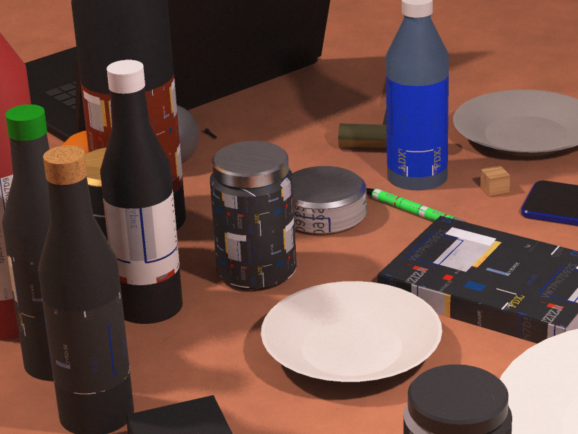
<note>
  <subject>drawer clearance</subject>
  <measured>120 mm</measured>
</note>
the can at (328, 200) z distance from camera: 1388 mm
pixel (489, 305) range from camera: 1239 mm
